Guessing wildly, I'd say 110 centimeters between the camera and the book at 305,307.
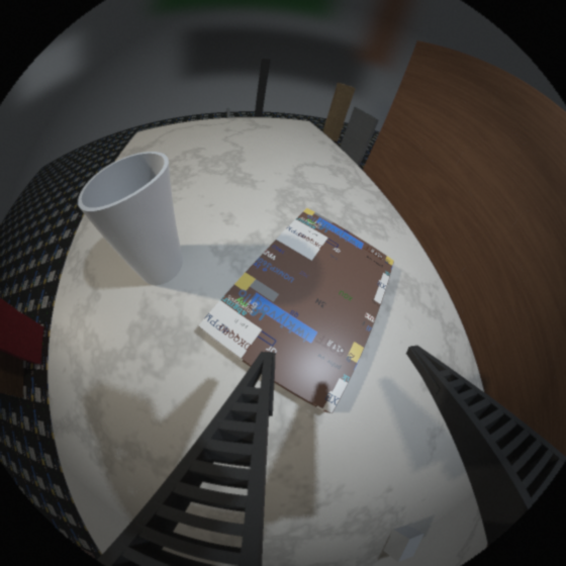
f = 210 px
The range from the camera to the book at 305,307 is 17 centimeters.
